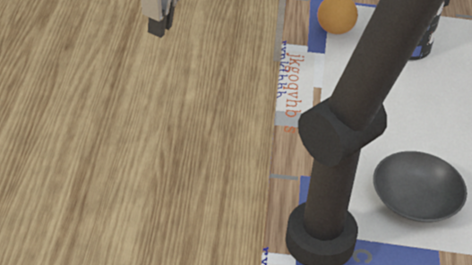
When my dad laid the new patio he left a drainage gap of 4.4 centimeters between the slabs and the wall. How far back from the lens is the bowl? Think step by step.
Real size: about 11.3 cm
Edge pixels: (374, 175), (466, 198)
Size in pixels = sqrt((466 - 374)^2 + (198 - 175)^2) = 95 px
Focal length: about 830 px
Depth = focal length * real size / size in pixels = 830 * 11.3 / 95 = 98.7 cm
